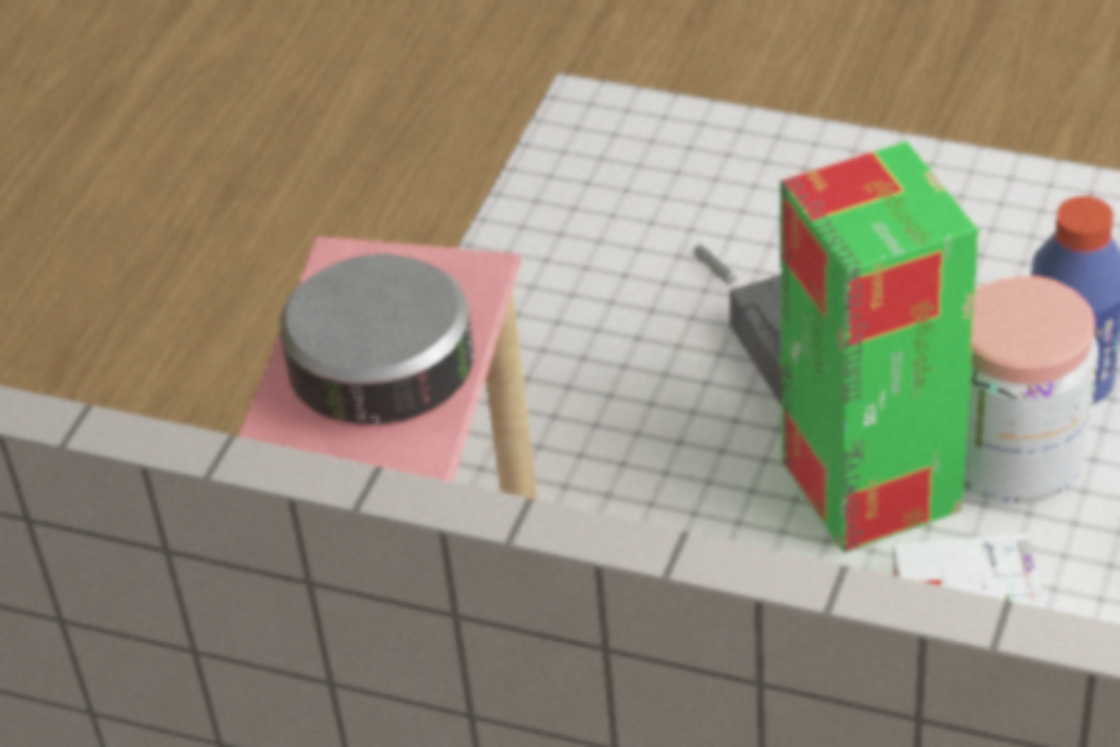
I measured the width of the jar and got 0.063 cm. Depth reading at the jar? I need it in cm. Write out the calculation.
0.063 cm can't be right, so I'll go by the picture.
True span ≈ 6.3 cm
Edges: (969, 386), (1092, 394)
Apparent span = √((1092 − 969)² + (394 − 386)²) = 123 px
Focal length ≈ 2580 px
Distance = focal length × true span ÷ apparent span = 2580 × 6.3 ÷ 123 = 132.1 cm
